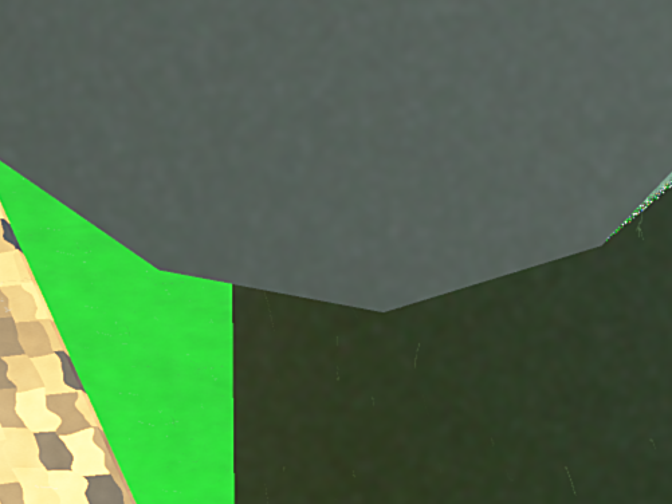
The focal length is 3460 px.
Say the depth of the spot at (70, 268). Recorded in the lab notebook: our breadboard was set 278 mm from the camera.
Around 3511 mm

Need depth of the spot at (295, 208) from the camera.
Around 325 mm

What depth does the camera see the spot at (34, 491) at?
Around 1021 mm

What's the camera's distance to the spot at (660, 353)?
Around 1242 mm

